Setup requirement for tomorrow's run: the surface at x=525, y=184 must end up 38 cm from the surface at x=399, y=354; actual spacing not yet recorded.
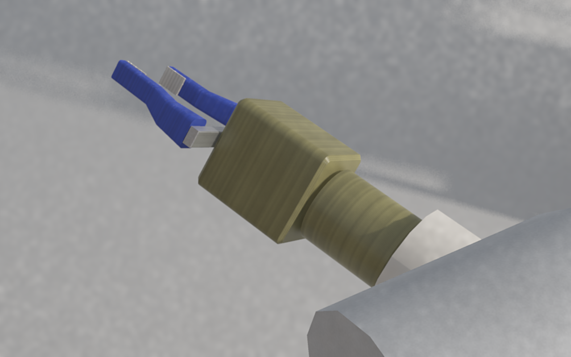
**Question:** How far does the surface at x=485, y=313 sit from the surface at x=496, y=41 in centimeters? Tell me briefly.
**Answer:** 89 cm or so.

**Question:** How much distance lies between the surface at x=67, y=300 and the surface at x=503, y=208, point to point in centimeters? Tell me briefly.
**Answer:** Close to 42 cm.

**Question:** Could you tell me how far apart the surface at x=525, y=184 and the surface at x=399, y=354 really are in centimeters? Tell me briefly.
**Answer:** Roughly 72 cm in a straight line.

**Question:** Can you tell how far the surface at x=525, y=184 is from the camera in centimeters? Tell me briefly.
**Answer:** Approximately 94 cm.

